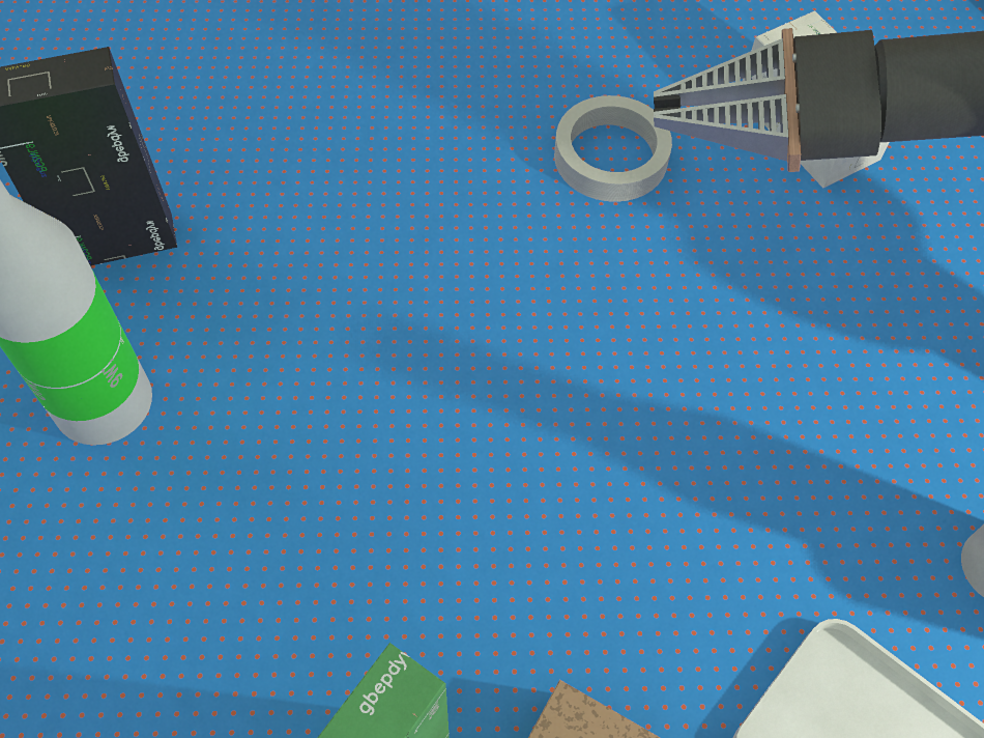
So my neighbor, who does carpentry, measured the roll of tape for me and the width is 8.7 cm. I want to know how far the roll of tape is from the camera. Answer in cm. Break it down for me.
True size ≈ 8.7 cm (given)
Opposite edges: (555, 141), (669, 155)
Size in pixels = √((669 - 555)² + (155 - 141)²) = 115 px
Focal length ≈ 1090 px
Depth = focal length × true size / size in pixels = 1090 × 8.7 / 115 = 82.5 cm
